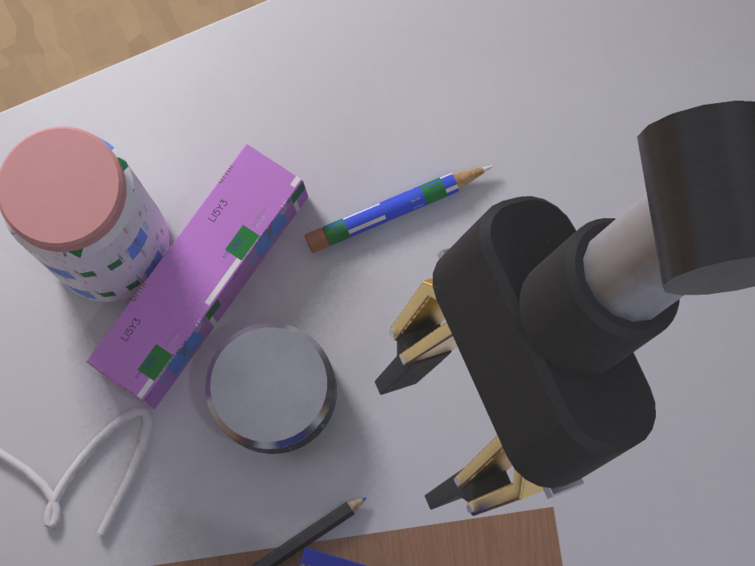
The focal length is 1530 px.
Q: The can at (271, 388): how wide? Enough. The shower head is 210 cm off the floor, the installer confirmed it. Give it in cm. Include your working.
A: Depth ≈ 100.7 cm
Edge pixels: (216, 421), (325, 355)
Span in the image = √((325 - 216)² + (421 - 355)²) = 127 px
Real span = depth · span in the image / focal length = 100.7 · 127 / 1530 = 8.4 cm
